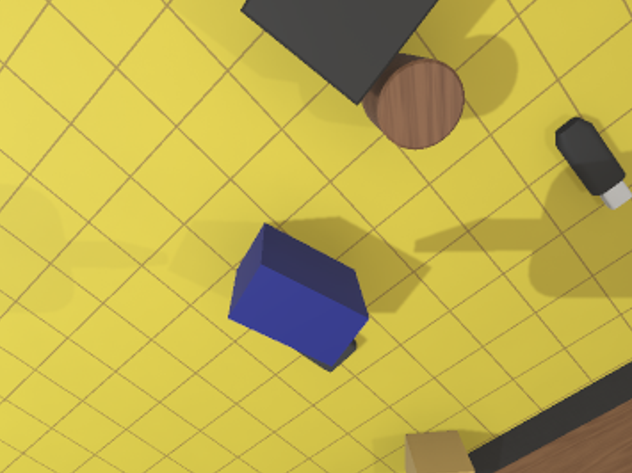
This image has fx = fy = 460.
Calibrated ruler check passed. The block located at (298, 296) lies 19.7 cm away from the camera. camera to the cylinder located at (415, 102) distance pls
It's 17.5 cm away.
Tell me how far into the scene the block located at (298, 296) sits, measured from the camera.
No need to estimate: it's 19.7 cm.
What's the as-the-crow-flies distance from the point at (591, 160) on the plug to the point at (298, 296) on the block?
I get 14.7 cm.
